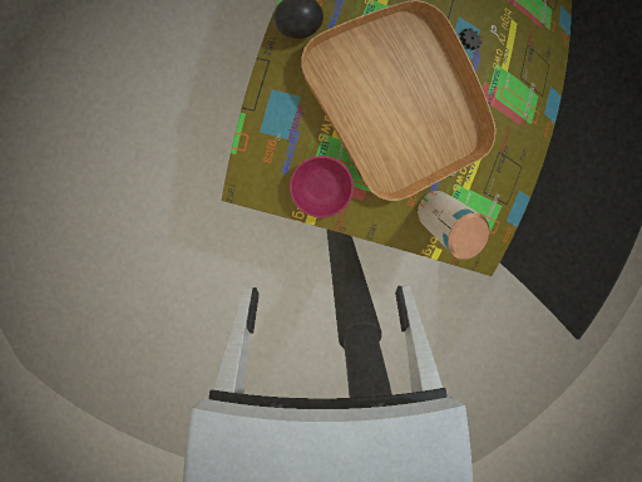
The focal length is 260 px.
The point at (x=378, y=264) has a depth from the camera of 120.2 cm.
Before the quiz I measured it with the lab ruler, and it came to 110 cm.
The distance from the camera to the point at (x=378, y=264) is 110 cm.
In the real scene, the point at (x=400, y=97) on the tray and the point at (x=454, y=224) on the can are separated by 18.4 cm, point to point.
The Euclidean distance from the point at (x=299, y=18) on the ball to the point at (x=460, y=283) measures 127.4 cm.
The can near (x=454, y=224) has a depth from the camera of 27 cm.
